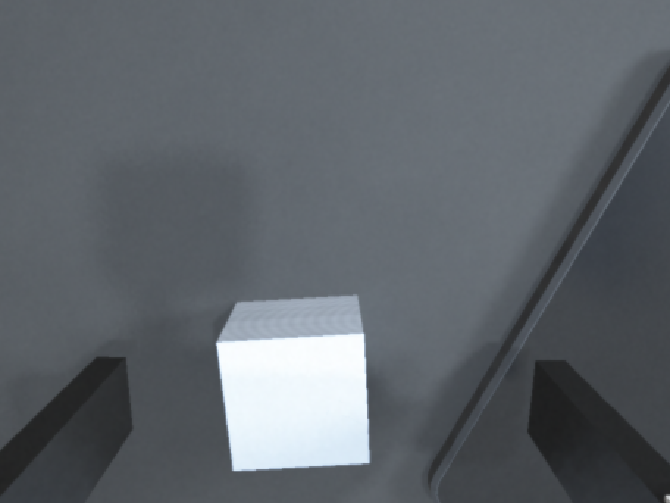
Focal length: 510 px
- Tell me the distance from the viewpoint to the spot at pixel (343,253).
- Around 150 mm.
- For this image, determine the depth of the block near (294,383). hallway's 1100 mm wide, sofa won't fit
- Around 128 mm.
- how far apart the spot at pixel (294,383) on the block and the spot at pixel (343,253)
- Around 41 mm.
